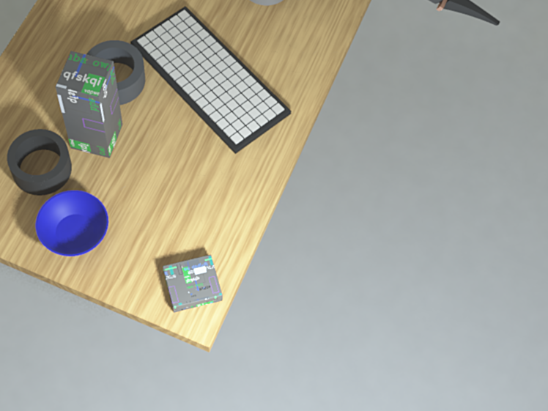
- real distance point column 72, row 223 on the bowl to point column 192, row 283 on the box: 0.8 feet
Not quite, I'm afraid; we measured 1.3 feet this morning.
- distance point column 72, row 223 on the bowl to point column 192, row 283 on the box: 1.3 feet
